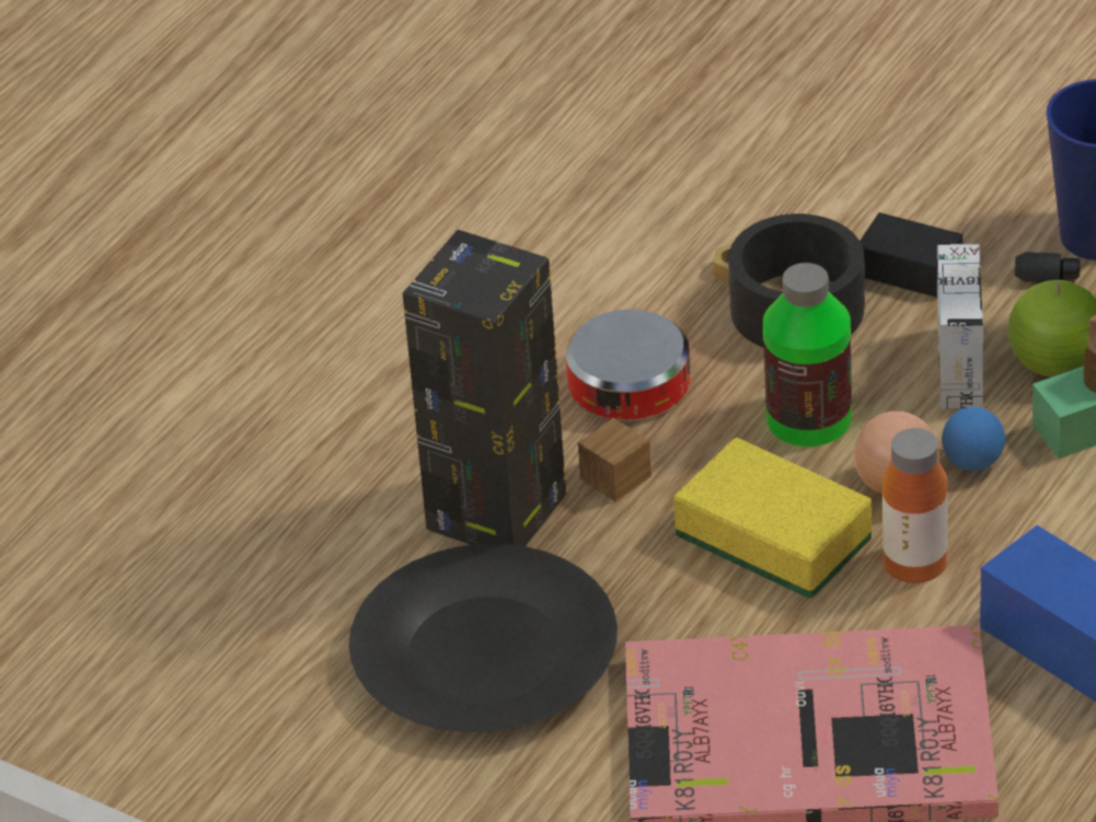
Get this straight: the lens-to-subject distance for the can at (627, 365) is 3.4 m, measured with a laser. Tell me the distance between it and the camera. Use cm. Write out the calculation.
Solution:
Depth = 340.0 cm, as given
So the depth is 340.0 cm.
